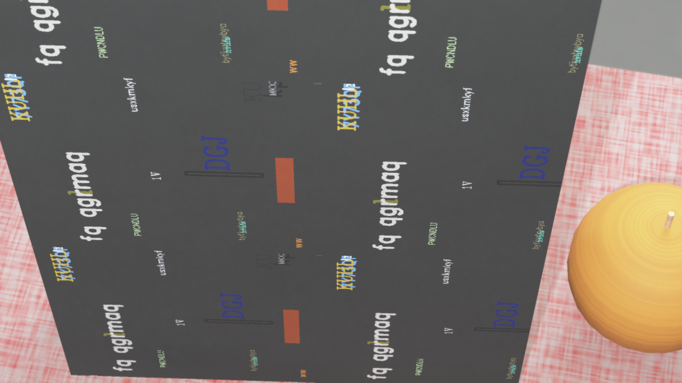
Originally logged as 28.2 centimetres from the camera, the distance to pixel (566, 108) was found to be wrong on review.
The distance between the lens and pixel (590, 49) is 51.2 centimetres.
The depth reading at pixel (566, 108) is 53.9 centimetres.
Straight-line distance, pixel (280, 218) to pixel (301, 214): 0.9 centimetres.
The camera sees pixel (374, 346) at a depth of 68.6 centimetres.
